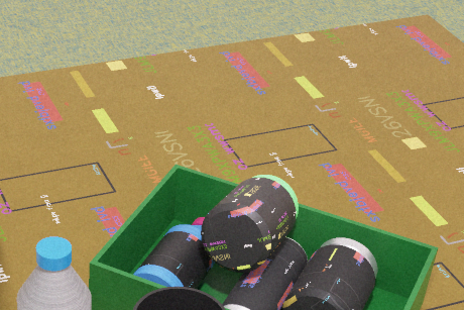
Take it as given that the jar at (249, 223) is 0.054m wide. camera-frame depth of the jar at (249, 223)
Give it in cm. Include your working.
True span = 5.4 cm, as given
Edge pixels: (225, 197), (275, 247)
Span in the image = √((275 - 225)² + (247 - 197)²) = 71 px
Focal length ≈ 1070 px
Distance from the camera = focal length × true span / span in the image = 1070 × 5.4 / 71 = 81.4 cm
